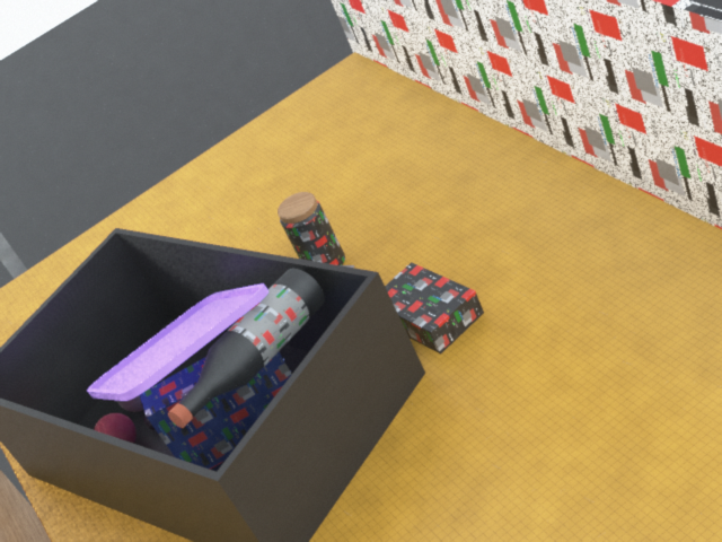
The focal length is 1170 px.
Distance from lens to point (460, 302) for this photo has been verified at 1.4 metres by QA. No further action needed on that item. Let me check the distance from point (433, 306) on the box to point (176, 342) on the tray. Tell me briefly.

I get 0.31 metres.

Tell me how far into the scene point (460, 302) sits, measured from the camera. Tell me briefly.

Using the given value, 1.4 metres.

